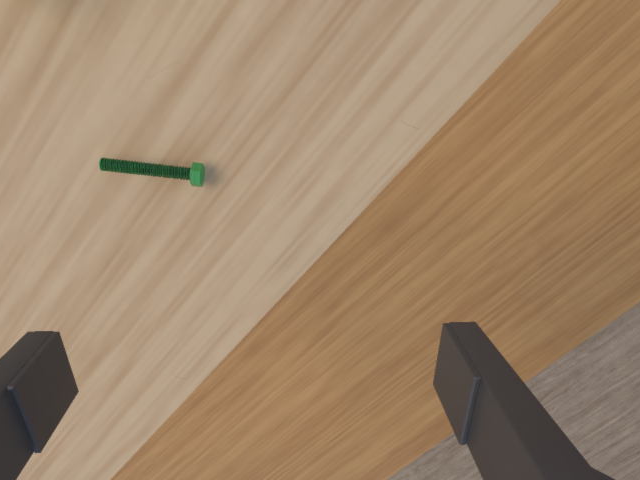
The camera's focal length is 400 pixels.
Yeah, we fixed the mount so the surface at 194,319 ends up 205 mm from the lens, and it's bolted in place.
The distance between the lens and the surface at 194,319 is 205 mm.
